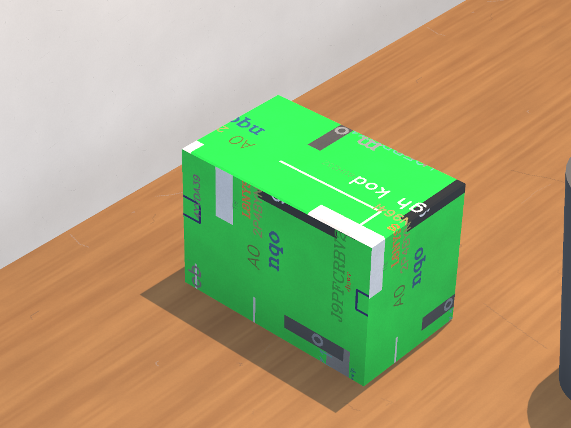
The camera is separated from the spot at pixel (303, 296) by 73.3 centimetres.
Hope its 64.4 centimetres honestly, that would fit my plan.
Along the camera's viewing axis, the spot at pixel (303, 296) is 73.3 centimetres out.
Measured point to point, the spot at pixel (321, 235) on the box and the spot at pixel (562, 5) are 40.2 centimetres apart.
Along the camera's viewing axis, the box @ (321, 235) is 70.5 centimetres out.
